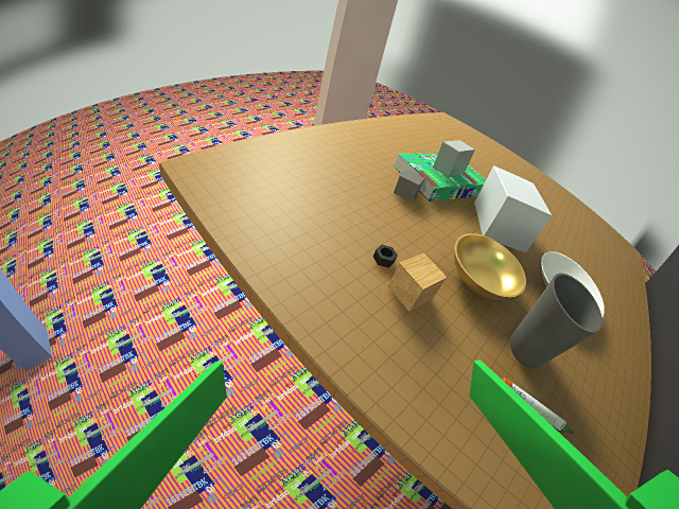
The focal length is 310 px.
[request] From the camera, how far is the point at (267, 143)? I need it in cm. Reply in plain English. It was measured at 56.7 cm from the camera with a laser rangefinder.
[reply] I'll go with the given 56.7 centimetres.
